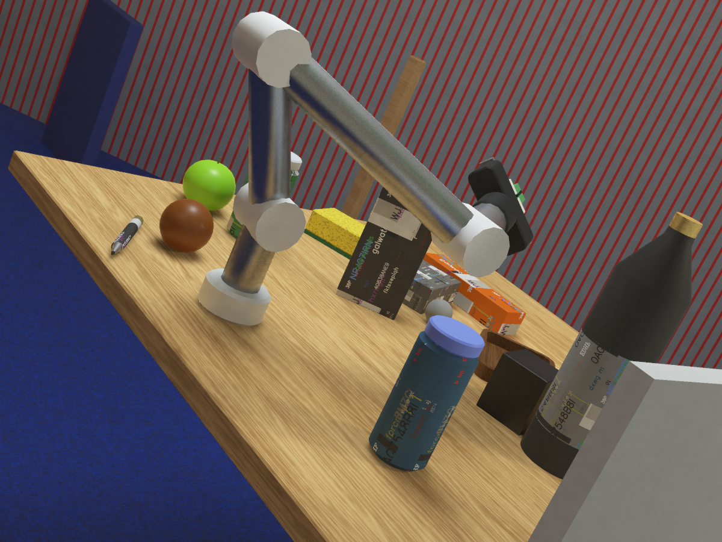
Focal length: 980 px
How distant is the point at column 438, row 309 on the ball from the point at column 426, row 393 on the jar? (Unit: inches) Around 17.9 in, point to point.
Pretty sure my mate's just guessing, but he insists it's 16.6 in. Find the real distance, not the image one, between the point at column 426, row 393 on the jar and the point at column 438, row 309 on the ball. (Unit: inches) Estimated: 17.9 in.
